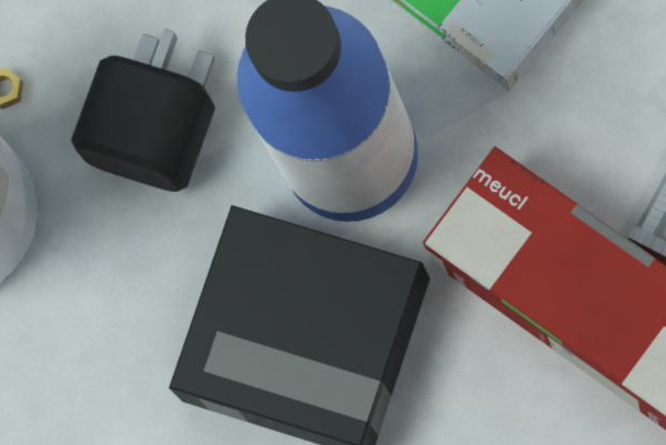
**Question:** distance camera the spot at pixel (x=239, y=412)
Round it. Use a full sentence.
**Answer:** The spot at pixel (x=239, y=412) is at a depth of 1.24 m.

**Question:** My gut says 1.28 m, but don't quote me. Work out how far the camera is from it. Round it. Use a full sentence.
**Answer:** Seen from the camera, the spot at pixel (x=239, y=412) lies at a depth of 1.24 m.

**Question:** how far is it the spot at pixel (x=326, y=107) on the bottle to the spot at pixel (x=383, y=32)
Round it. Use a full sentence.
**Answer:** Going straight from the spot at pixel (x=326, y=107) on the bottle to the spot at pixel (x=383, y=32) covers 0.14 m.

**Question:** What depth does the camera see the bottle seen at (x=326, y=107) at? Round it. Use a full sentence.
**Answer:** The distance from the camera to the bottle seen at (x=326, y=107) is 1.15 m.

